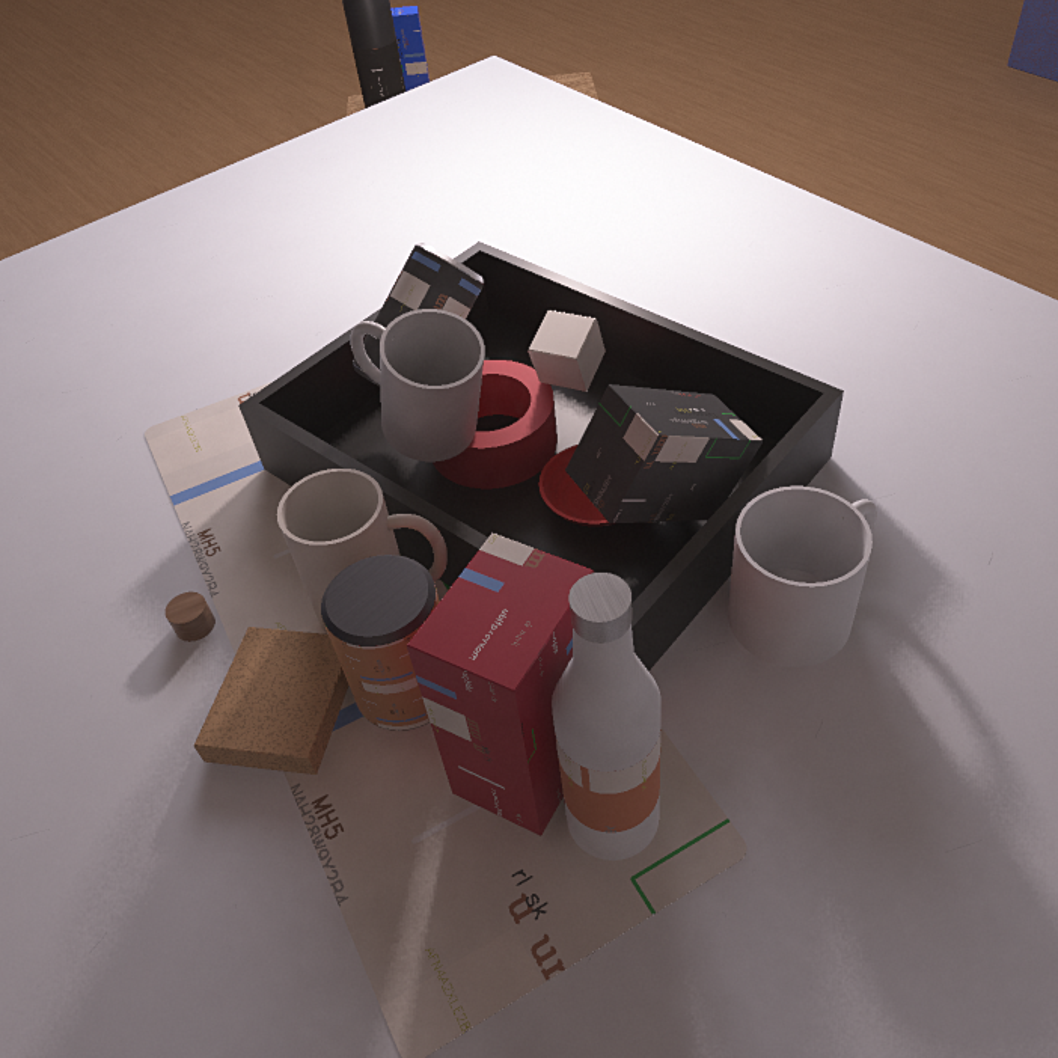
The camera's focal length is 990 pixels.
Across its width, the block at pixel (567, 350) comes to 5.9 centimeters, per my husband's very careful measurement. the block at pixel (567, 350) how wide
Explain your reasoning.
True span = 5.9 cm, as given
So the width is 5.9 cm.
